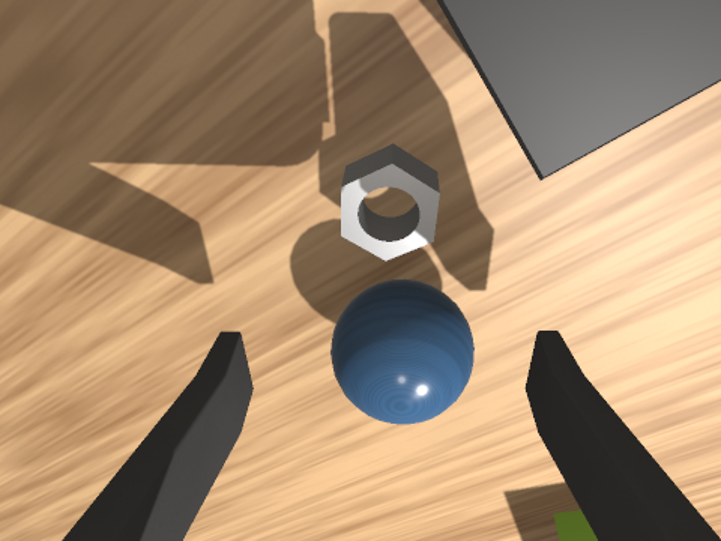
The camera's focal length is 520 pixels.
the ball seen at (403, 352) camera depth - 5.3 in
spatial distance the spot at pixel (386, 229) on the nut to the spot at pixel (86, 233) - 3.7 in
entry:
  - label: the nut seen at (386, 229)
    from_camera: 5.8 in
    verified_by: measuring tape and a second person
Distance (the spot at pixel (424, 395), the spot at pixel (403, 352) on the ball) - 0.5 in
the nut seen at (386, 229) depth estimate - 5.8 in
